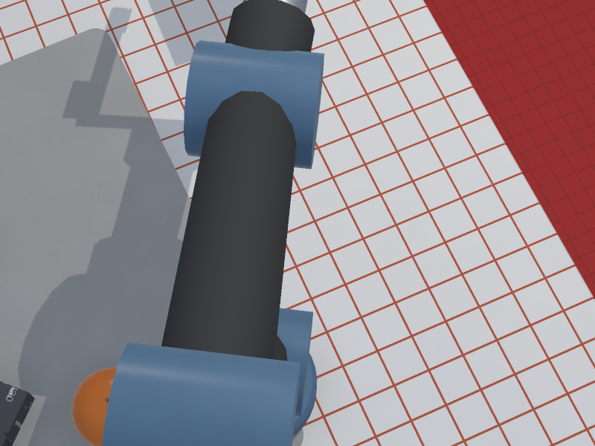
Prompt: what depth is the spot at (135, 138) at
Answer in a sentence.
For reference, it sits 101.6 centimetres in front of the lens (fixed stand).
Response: The distance from the camera to the spot at (135, 138) is 101.6 centimetres.

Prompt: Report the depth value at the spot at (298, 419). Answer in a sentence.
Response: The range from the camera to the spot at (298, 419) is 88.1 centimetres.

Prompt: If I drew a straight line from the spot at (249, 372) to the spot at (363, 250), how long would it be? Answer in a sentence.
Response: In the real scene, the spot at (249, 372) and the spot at (363, 250) are separated by 46.7 centimetres, point to point.

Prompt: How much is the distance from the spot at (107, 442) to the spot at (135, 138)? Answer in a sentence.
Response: As the crow flies, the spot at (107, 442) to the spot at (135, 138) is 55.1 centimetres.

